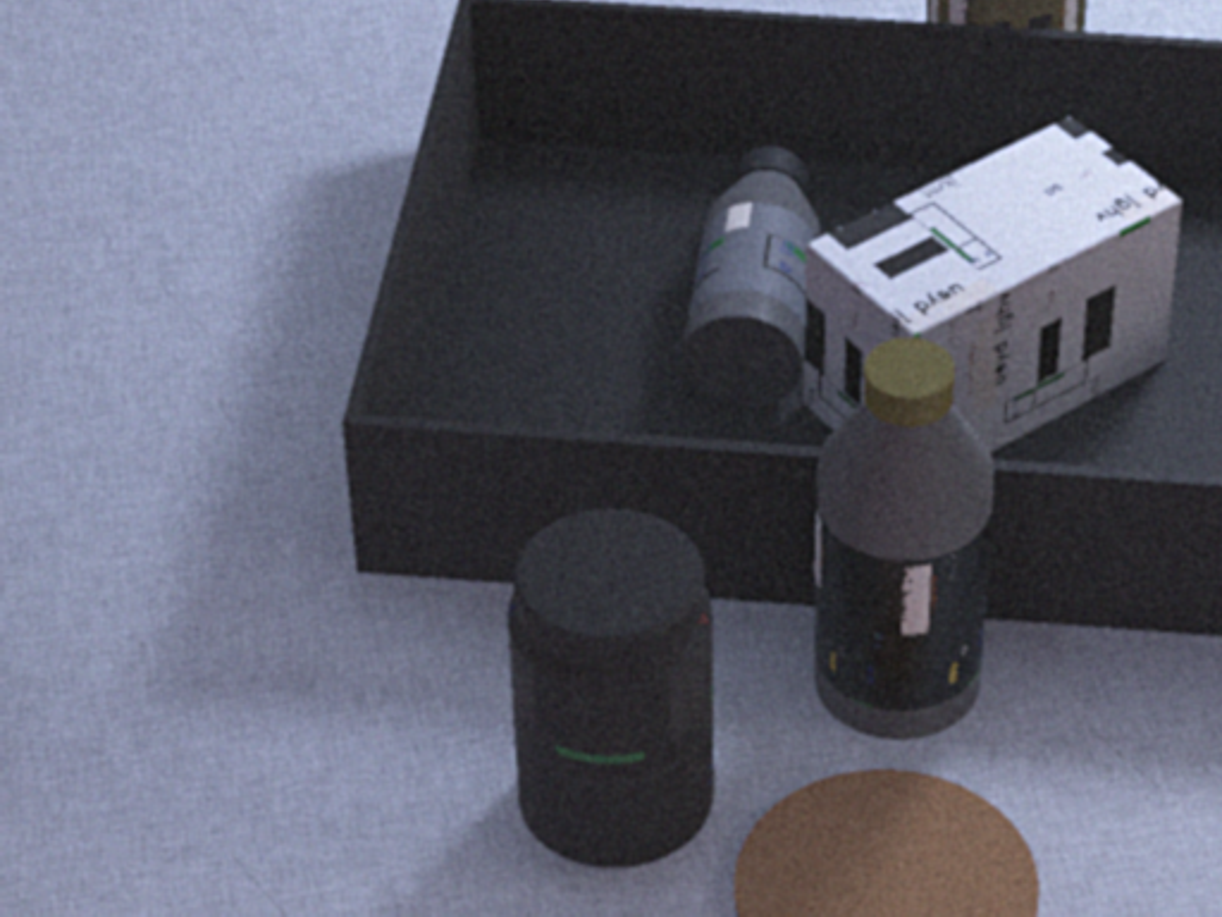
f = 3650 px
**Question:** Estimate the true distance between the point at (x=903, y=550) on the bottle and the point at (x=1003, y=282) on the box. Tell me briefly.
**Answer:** The distance is about 6.1 in.

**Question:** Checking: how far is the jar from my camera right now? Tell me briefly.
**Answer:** Its depth is about 46.2 in.

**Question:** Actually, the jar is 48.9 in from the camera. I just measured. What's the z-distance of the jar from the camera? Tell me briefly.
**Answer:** Based on your figure, 48.9 in.

